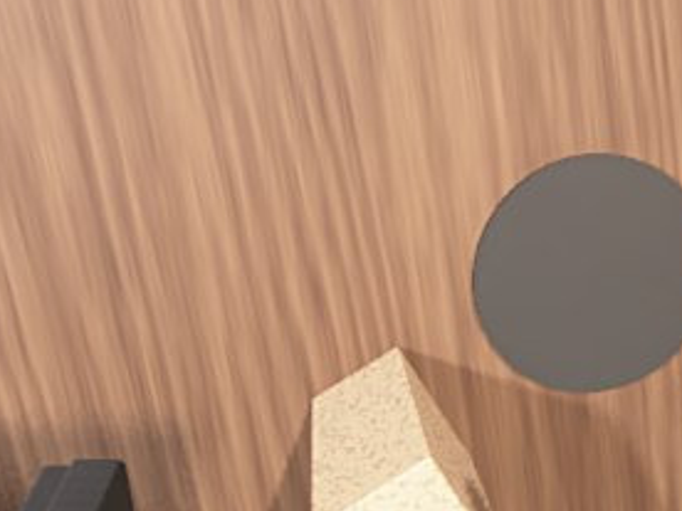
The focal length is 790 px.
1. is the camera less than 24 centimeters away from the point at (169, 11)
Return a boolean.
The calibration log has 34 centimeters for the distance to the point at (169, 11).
false
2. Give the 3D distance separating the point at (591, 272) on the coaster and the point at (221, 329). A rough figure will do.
18 centimeters
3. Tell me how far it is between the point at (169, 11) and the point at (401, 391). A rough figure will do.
19 centimeters
